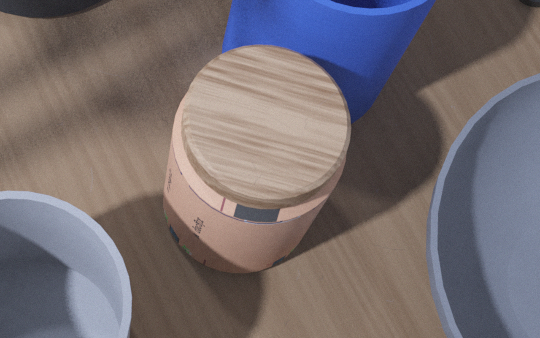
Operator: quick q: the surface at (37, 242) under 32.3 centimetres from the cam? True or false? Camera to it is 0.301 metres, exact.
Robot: True
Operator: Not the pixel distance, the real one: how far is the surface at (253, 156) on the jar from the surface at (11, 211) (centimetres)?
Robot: It comes to 7.6 centimetres.
